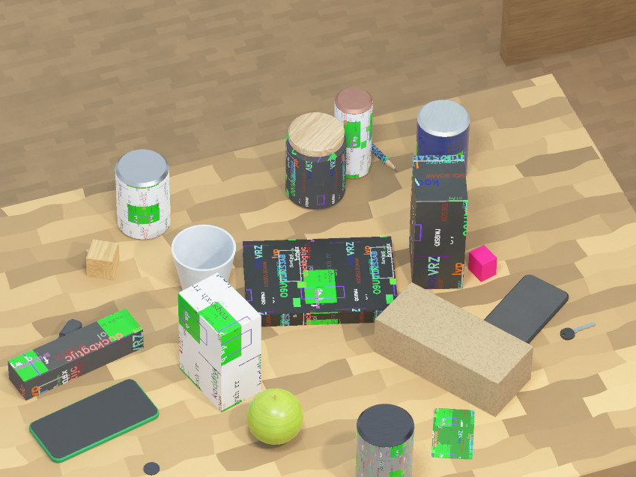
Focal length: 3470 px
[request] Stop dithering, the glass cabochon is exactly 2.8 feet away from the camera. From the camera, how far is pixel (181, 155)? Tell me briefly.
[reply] 19.8 feet or so.
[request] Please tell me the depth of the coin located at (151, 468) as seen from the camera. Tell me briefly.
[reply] That's 14.8 feet.
